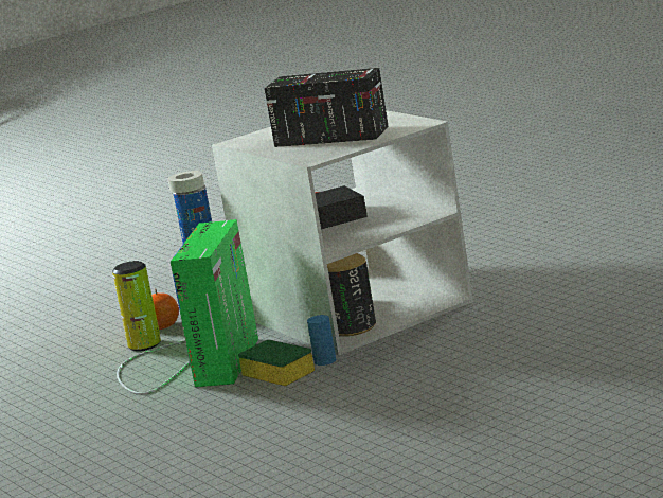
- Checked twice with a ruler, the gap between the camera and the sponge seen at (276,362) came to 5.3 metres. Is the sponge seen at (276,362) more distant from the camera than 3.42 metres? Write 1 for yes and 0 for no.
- 1
